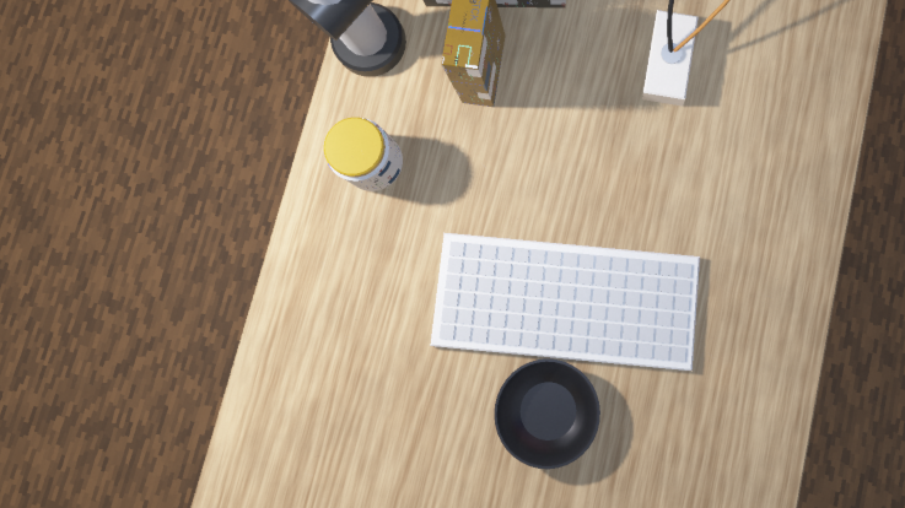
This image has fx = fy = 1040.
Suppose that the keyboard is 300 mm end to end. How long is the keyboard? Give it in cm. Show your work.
Actual span = 30.0 cm (your figure)
There's nothing to calculate: the length is 30.0 cm.
